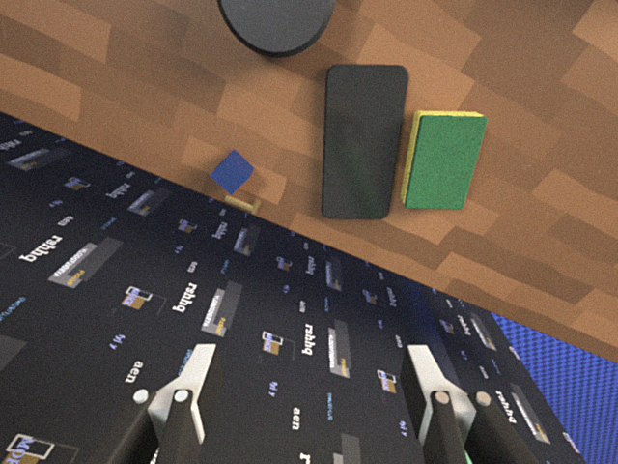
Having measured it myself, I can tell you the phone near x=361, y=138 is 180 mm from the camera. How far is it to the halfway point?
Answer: 90 mm
